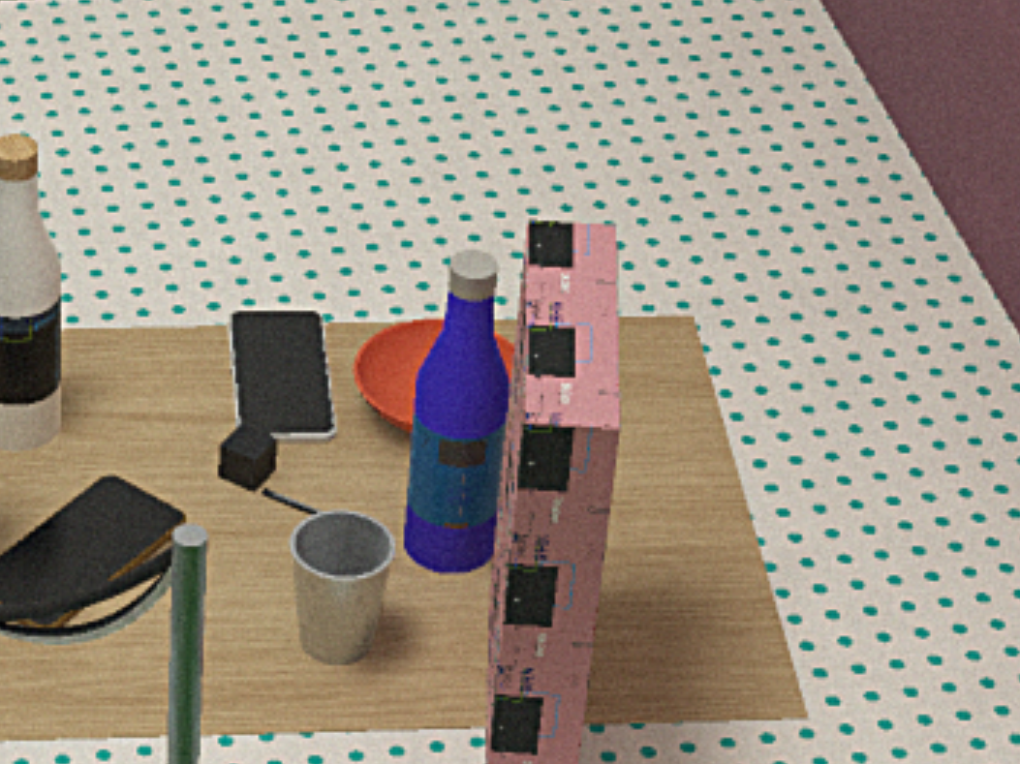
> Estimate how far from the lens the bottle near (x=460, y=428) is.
Close to 2.29 metres.
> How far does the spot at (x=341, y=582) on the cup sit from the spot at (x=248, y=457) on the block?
0.19 metres or so.
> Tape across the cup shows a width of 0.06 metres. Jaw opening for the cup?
0.06 metres
